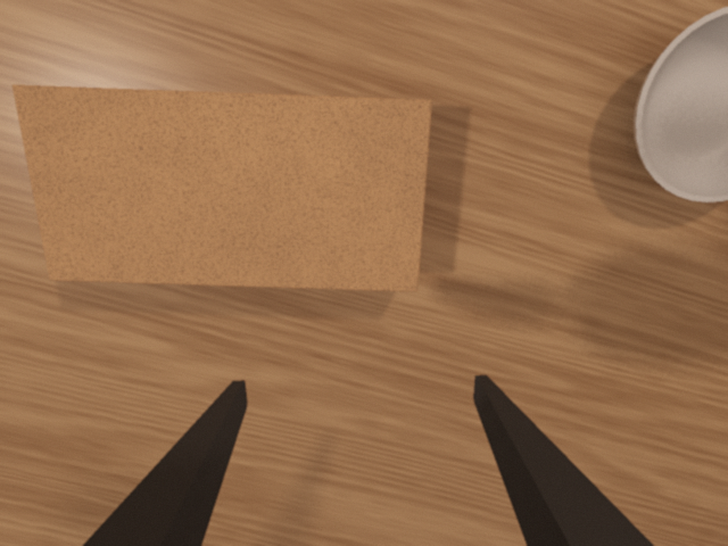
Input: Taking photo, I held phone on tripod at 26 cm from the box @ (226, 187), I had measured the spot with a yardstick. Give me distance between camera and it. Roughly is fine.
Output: 26 cm.
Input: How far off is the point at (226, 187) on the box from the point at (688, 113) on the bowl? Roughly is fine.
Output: Approx. 30 cm.
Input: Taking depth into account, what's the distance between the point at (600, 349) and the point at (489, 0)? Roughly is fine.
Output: Approx. 26 cm.
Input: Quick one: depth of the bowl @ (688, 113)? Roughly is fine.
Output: Approx. 29 cm.
